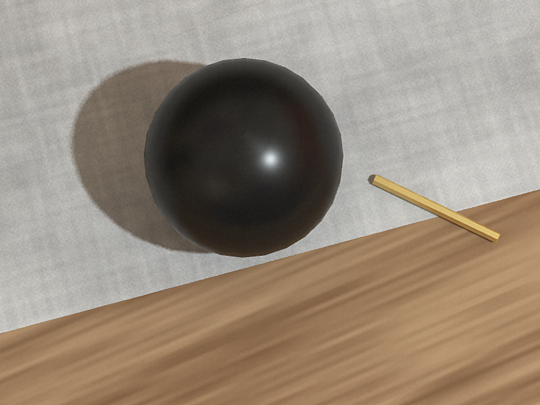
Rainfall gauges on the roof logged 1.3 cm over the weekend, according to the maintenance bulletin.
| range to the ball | 53.7 cm |
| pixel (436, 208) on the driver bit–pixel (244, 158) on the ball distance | 9.1 cm |
